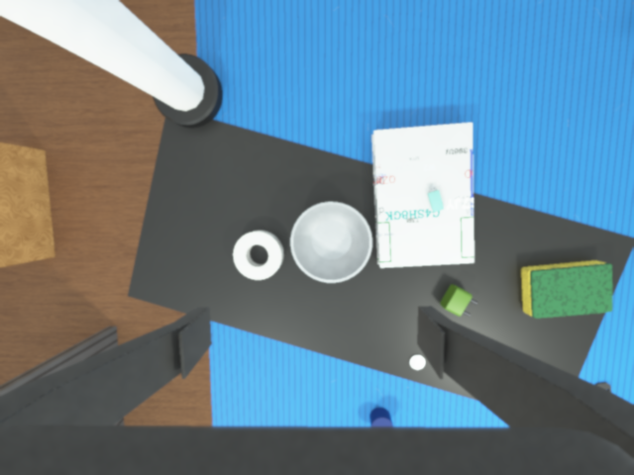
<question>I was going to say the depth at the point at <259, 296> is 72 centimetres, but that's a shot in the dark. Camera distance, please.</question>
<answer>Roughly 44.8 centimetres.</answer>
